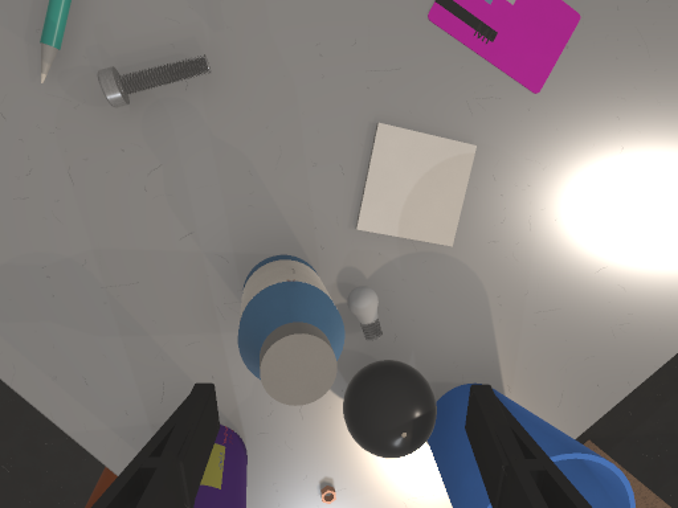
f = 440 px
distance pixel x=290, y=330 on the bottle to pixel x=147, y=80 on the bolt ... 152 mm
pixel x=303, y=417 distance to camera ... 293 mm
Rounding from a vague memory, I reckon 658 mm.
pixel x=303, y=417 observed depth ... 293 mm
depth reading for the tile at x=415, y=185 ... 272 mm
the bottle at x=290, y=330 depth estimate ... 173 mm
